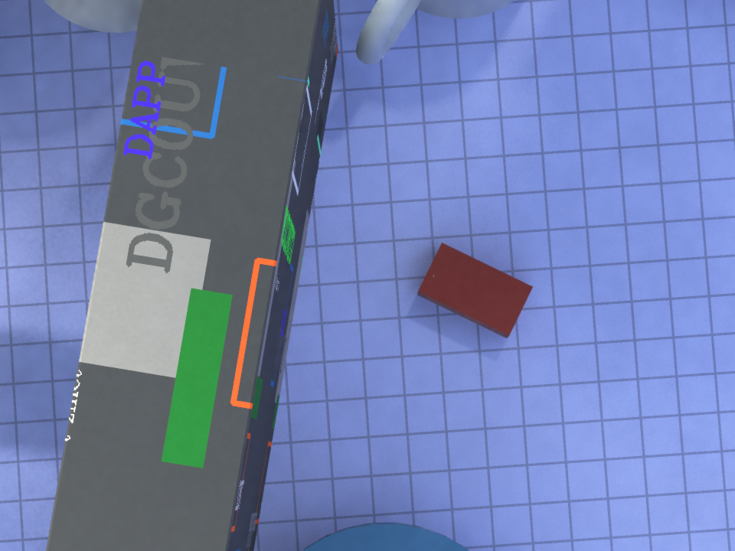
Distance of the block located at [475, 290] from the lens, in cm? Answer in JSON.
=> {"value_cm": 102.7}
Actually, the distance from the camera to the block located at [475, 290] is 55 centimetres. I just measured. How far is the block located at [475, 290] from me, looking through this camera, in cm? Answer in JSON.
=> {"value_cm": 55}
